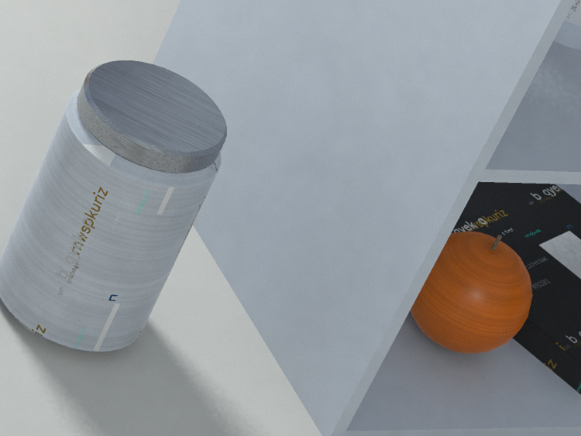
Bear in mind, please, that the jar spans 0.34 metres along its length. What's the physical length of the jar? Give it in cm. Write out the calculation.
Real span ≈ 34.0 cm, as given
Answer: 34.0 cm
